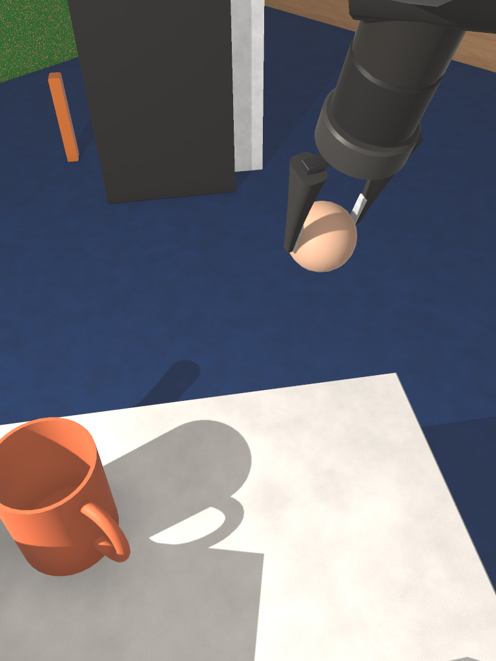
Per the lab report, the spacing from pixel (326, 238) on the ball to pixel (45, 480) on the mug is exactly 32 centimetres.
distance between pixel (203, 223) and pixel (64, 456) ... 170.5 centimetres
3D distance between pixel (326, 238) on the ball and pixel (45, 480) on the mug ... 32 centimetres
